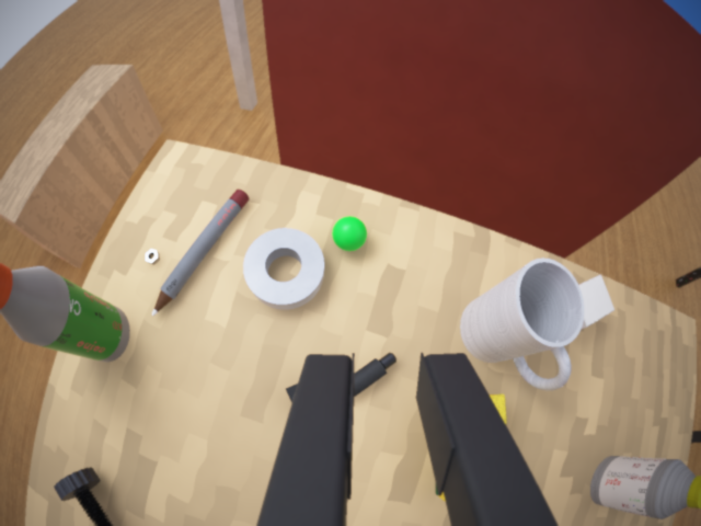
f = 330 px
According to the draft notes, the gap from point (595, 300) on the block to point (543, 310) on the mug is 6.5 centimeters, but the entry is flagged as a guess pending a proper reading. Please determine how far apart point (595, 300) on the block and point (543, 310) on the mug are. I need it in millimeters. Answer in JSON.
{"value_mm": 80}

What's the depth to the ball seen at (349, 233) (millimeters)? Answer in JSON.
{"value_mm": 281}

